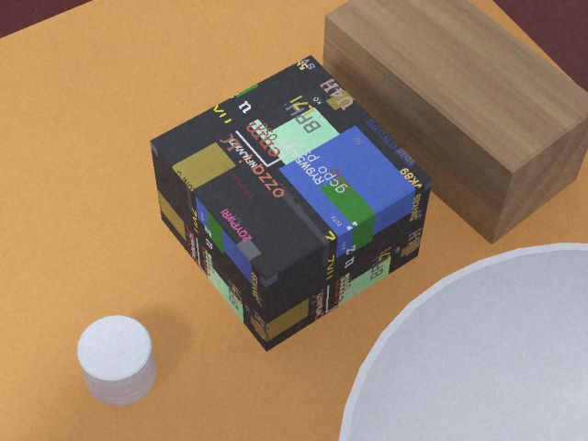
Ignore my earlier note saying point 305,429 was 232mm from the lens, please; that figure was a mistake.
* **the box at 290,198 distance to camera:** 414mm.
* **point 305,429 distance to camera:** 422mm.
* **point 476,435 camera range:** 414mm.
